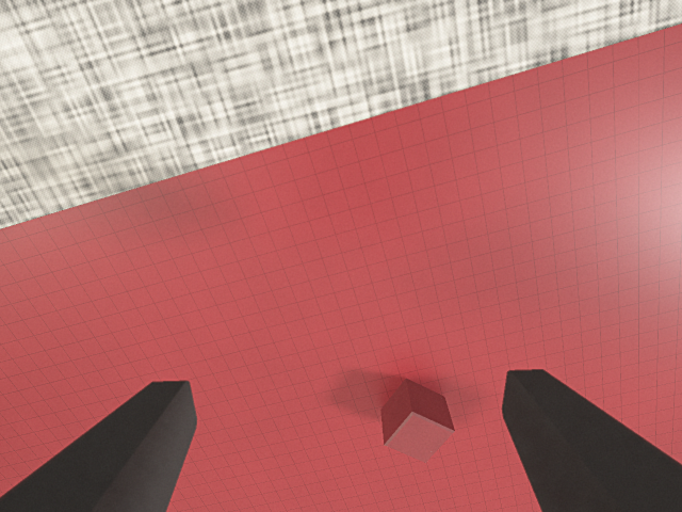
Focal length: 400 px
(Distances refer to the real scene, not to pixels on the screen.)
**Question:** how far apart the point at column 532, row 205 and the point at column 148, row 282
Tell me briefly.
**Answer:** Looks like 15.4cm.

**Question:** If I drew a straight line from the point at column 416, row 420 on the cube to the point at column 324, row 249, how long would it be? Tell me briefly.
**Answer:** About 8cm apart.

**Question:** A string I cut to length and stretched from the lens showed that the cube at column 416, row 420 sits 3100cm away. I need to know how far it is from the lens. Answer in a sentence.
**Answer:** I think there's been a mix-up: it looks like 16.3cm, not 3100cm.

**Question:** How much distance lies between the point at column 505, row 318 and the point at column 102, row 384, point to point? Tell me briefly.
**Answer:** Close to 18.3cm.

